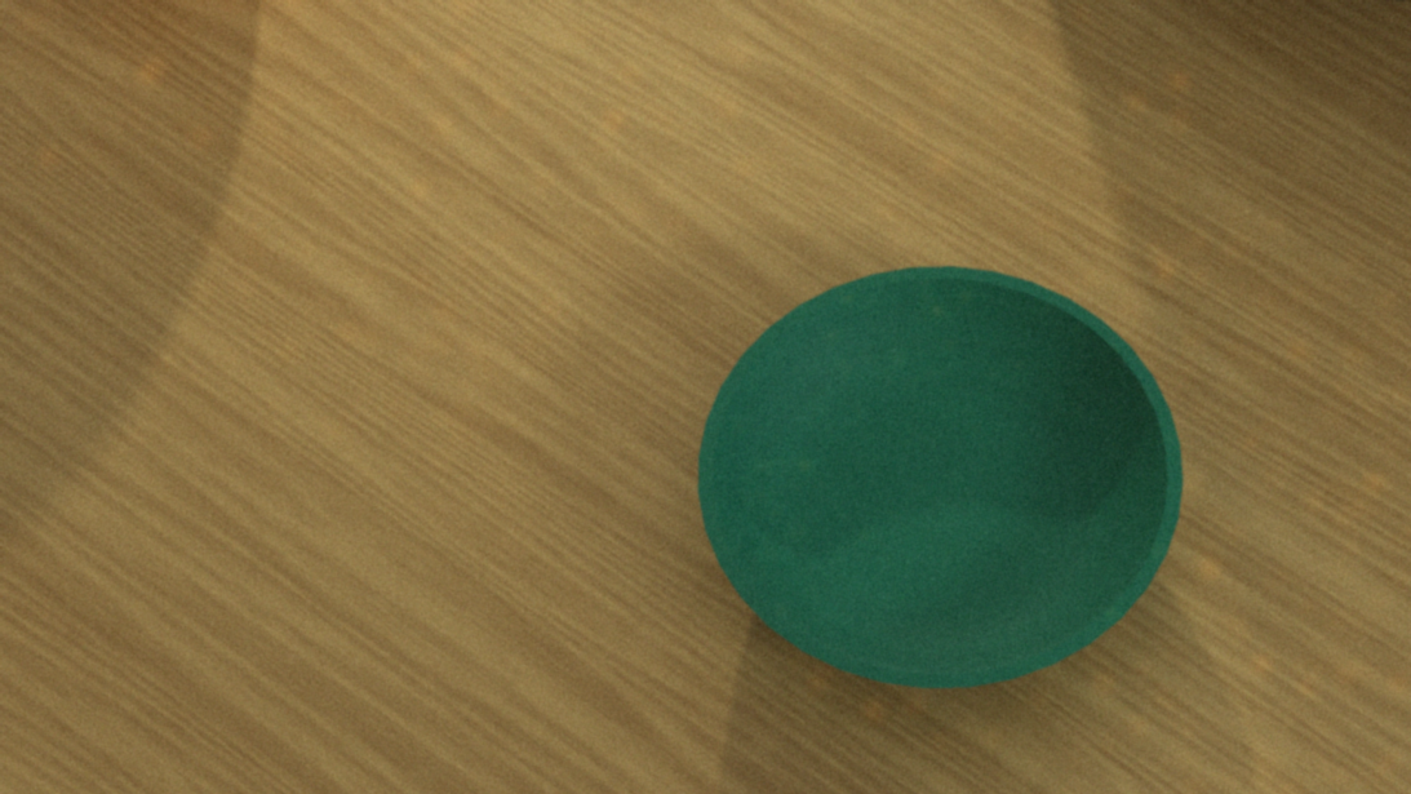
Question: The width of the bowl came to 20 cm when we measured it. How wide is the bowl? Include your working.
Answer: True size = 20.0 cm (from the question)
There's nothing to calculate: the width is 20.0 cm.
